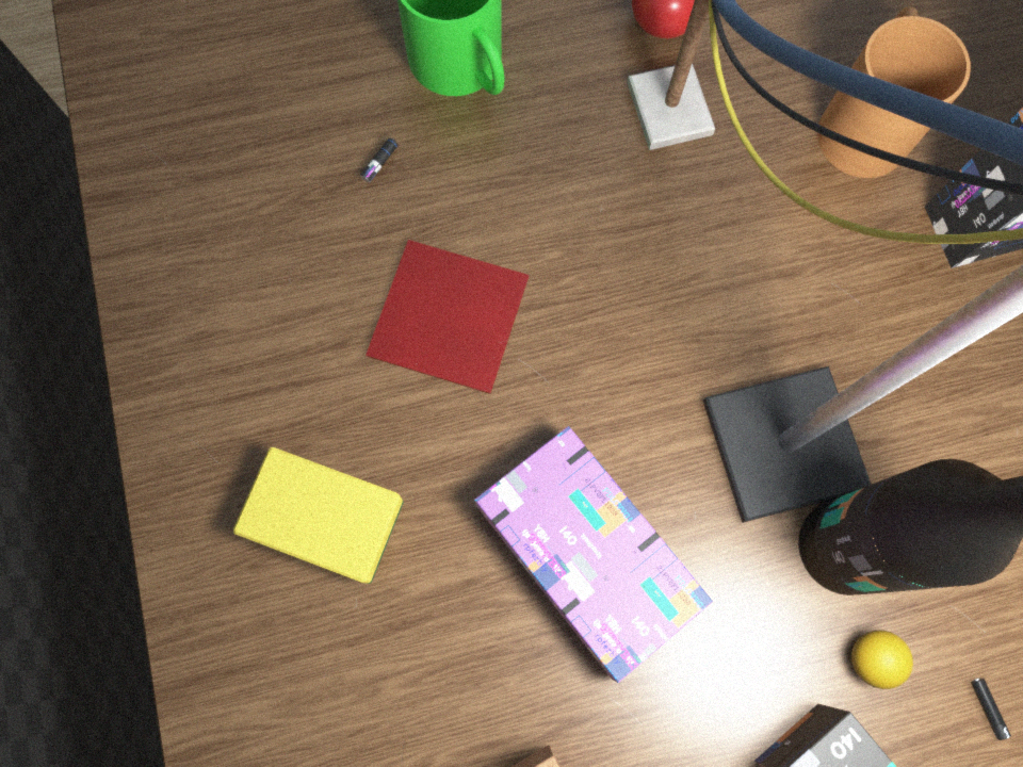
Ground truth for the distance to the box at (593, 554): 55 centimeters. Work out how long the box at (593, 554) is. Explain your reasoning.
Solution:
Distance from the camera = 55.0 cm (from the question)
Endpoints: (519, 464), (664, 642)
Size in pixels = sqrt((664 - 519)^2 + (642 - 464)^2) = 230 px
Focal length ≈ 910 px
Real size = distance from the camera * size in pixels / focal length = 55.0 * 230 / 910 = 13.9 cm
